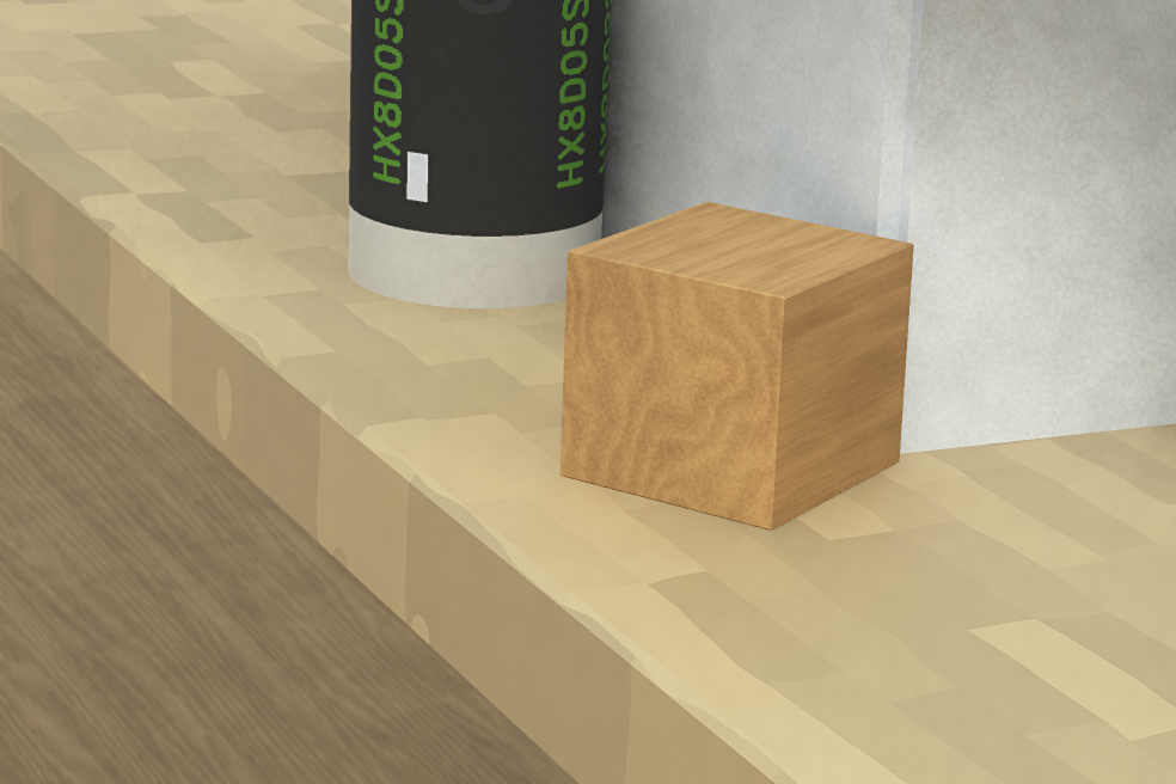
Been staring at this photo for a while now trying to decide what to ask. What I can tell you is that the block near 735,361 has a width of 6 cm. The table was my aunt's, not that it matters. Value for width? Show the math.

Physical size = 6.0 cm, as given
There's nothing to calculate: the width is 6.0 cm.
